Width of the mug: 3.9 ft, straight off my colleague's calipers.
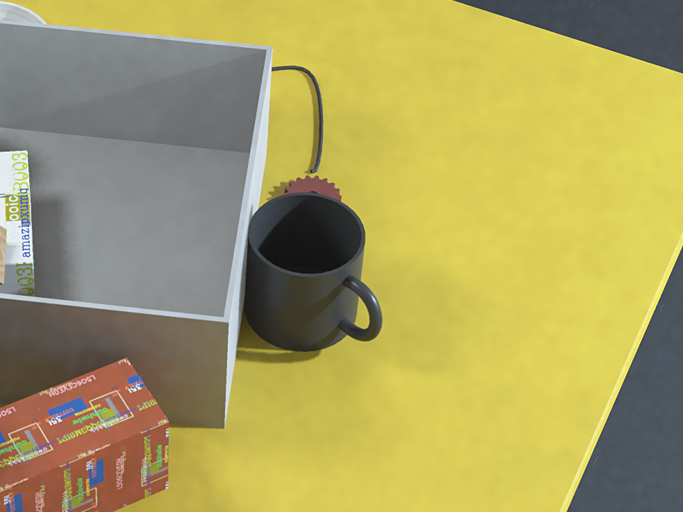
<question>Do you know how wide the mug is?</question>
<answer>It looks closer to 0.3 ft, so I'd double-check that 3.9 ft.</answer>
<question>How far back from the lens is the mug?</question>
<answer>Roughly 4.6 ft from the viewpoint.</answer>
